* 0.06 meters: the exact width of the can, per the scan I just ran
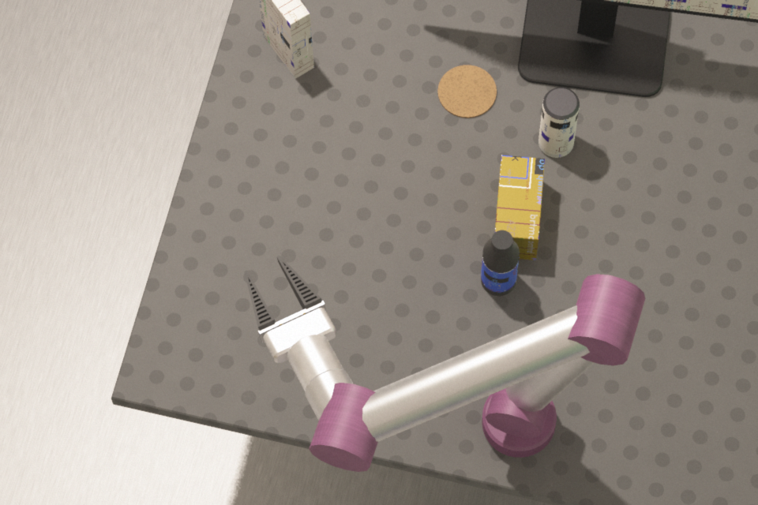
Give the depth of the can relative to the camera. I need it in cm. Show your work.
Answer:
Physical size = 6.0 cm (from the question)
Edges: (541, 120), (576, 124)
Apparent size = sqrt((576 - 541)^2 + (124 - 120)^2) = 35 px
Focal length ≈ 2330 px
Depth = focal length * physical size / apparent size = 2330 * 6.0 / 35 = 399.4 cm
